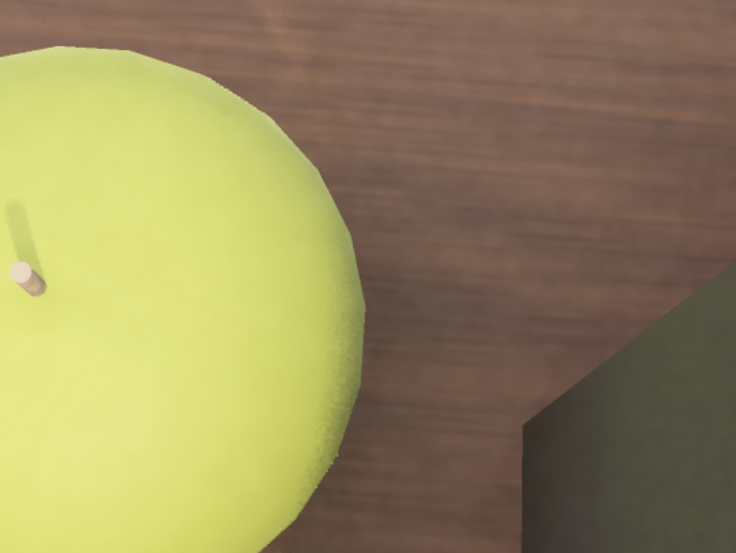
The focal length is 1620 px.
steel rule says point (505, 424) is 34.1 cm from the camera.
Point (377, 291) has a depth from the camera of 34.5 cm.
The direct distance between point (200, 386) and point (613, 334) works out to 12 cm.
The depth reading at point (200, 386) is 25.3 cm.
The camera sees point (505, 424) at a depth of 34.1 cm.
